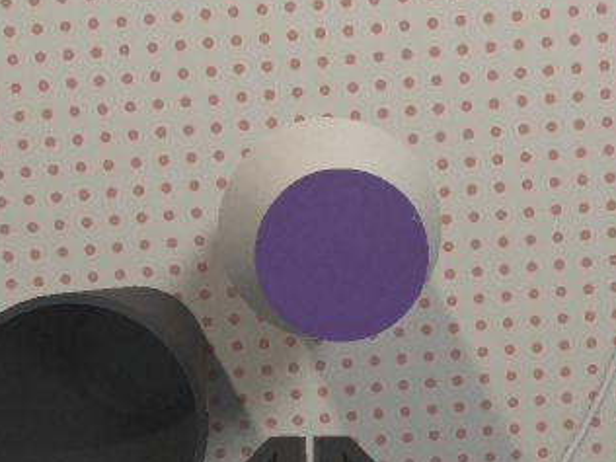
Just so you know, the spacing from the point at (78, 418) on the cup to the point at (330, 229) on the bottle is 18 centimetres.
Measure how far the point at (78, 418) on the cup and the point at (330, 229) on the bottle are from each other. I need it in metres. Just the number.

0.18

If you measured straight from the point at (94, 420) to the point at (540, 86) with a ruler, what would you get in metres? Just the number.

0.204

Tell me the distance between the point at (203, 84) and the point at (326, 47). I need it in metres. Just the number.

0.047

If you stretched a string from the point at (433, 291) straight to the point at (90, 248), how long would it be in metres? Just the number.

0.13

